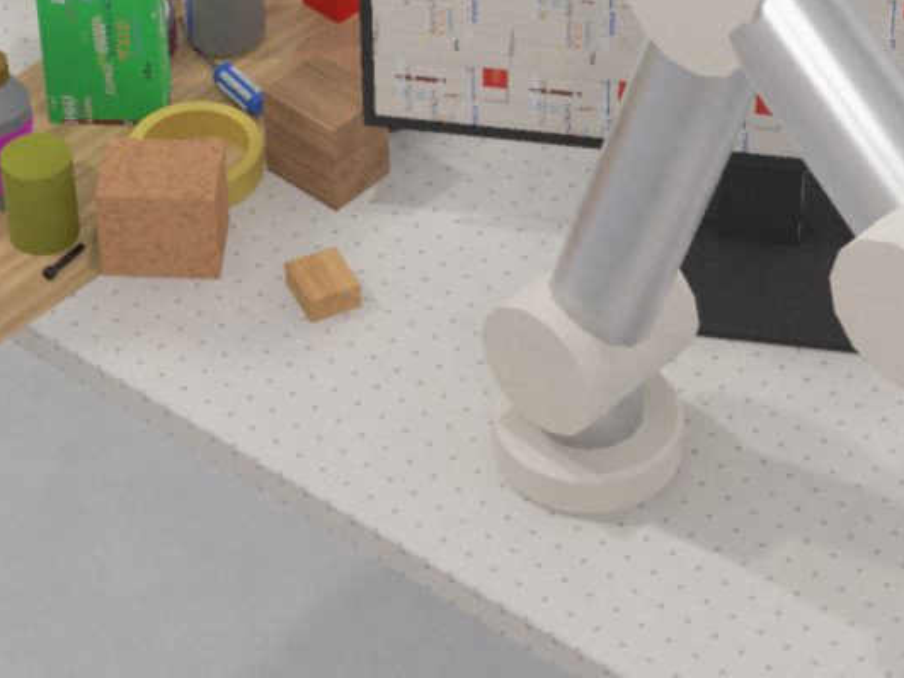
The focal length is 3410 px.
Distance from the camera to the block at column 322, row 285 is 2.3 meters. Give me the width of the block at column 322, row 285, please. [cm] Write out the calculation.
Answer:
Distance from the camera = 230.0 cm, as given
Edges: (293, 294), (353, 274)
Apparent span = sqrt((353 - 293)**2 + (294 - 274)**2) = 63 px
Actual span = distance from the camera * apparent span / focal length = 230.0 * 63 / 3410 = 4.2 cm
